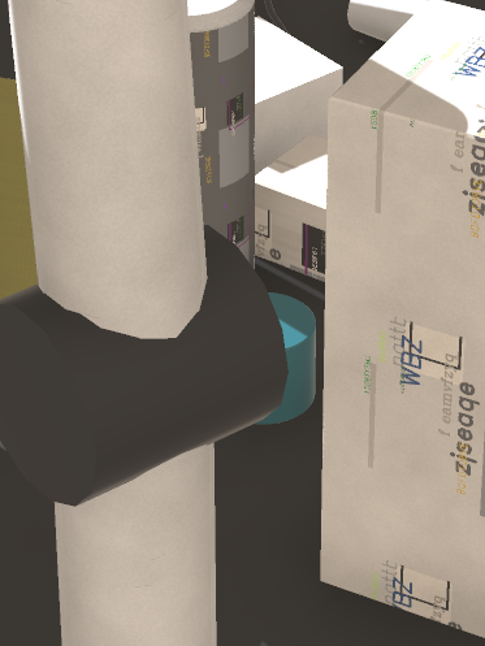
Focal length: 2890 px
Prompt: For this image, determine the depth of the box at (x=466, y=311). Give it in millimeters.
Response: 926 millimetres.

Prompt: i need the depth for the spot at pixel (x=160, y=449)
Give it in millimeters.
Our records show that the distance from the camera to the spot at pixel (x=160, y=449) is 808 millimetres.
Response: 808 millimetres.

